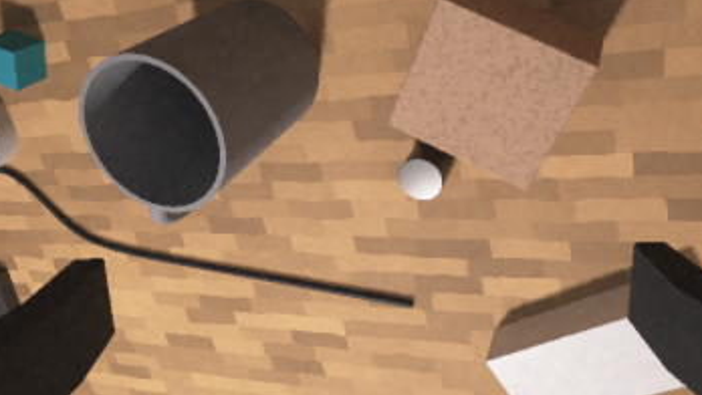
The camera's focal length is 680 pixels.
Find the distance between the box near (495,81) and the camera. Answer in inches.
Approx. 12.1 inches.
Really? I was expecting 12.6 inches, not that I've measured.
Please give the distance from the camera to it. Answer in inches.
Approx. 12.1 inches.
